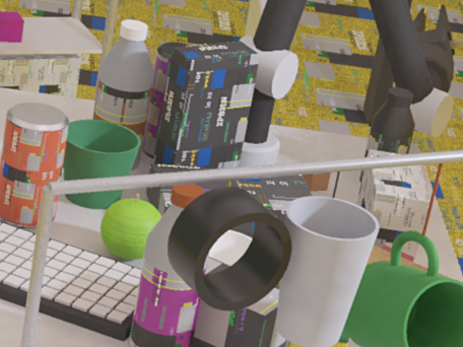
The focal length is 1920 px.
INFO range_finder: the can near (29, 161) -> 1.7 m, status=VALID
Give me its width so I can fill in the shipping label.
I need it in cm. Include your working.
Depth = 170.0 cm (from the question)
Opposite edges: (0, 161), (61, 169)
Span in the image = √((61 − 0)² + (169 − 161)²) = 62 px
Actual span = depth × span in the image / focal length = 170.0 × 62 / 1920 = 5.5 cm
